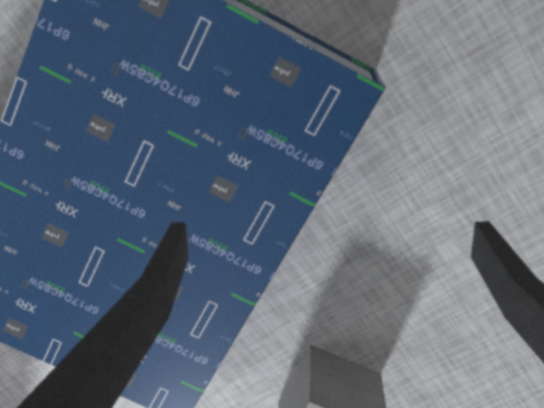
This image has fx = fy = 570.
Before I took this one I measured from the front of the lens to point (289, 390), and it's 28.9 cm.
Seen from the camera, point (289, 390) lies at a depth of 28.9 cm.
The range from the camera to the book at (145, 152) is 21.4 cm.
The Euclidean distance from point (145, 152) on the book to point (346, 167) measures 8.7 cm.
